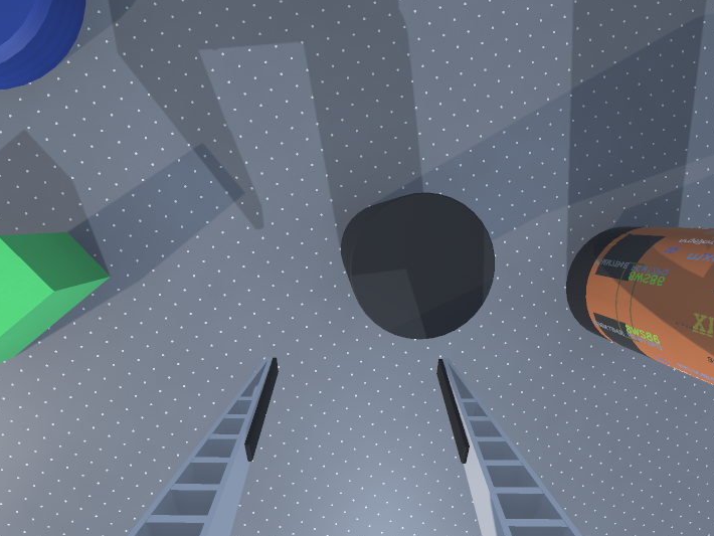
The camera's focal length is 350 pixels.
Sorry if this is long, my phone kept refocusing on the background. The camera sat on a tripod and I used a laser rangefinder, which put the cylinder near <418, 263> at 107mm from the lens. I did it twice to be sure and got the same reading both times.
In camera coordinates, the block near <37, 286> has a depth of 134mm.
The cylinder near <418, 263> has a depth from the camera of 107mm.
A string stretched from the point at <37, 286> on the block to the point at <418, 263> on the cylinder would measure 144mm.
